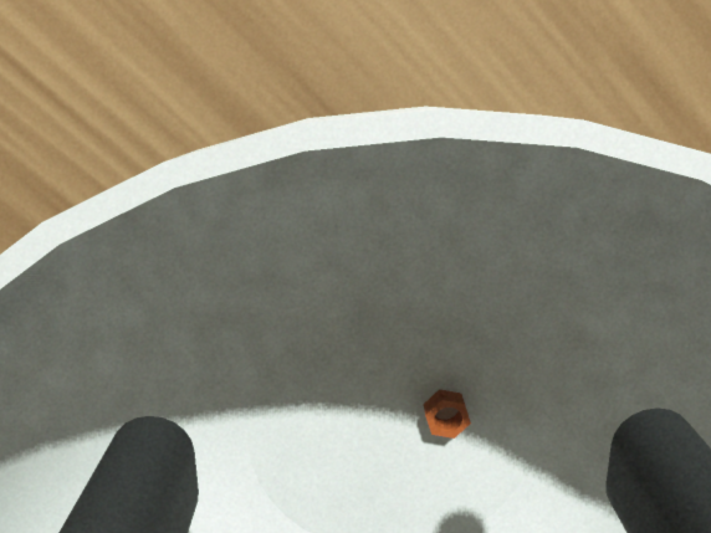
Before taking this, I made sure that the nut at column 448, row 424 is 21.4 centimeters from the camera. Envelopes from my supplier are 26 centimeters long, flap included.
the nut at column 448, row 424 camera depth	21.4 centimeters
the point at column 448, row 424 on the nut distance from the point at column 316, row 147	14 centimeters
